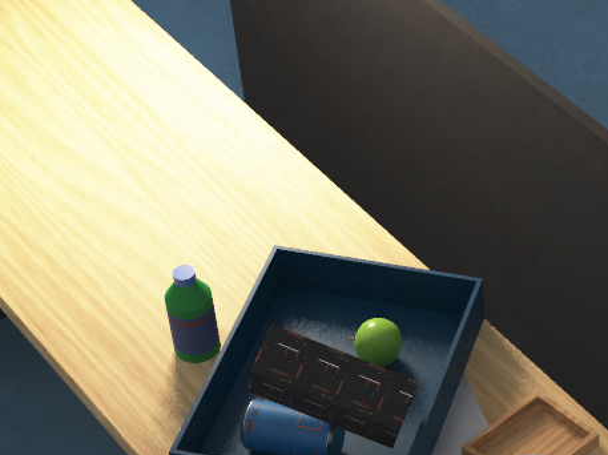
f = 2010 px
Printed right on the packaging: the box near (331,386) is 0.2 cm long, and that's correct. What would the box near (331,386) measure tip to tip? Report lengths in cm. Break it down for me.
0.2 cm can't be right, so I'll go by the picture.
Depth ≈ 249.5 cm
Opposite edges: (256, 356), (405, 415)
Size in pixels = √((405 - 256)² + (415 - 356)²) = 160 px
Real size = depth · size in pixels / focal length = 249.5 · 160 / 2010 = 19.9 cm
